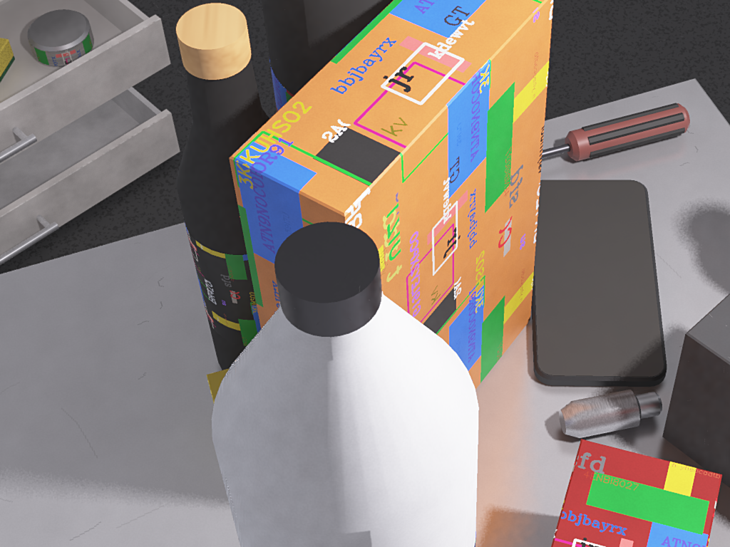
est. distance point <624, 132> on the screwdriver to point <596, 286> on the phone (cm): 11.4
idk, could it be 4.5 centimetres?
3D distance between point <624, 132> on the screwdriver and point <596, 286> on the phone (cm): 11.4
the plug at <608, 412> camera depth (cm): 68.8
